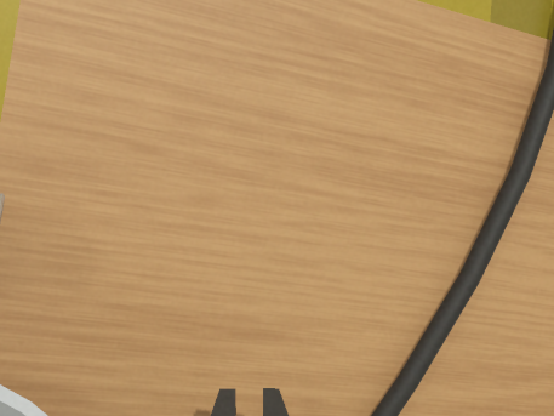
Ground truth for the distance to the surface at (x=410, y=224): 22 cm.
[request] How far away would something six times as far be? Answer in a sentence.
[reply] It works out to 132 cm.
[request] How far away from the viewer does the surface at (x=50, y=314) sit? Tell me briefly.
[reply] 18.2 cm.
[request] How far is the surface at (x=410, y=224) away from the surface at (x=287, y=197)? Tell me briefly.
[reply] Straight line: 4.4 cm.
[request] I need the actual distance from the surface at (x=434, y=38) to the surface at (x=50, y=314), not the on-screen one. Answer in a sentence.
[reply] It comes to 14.6 cm.
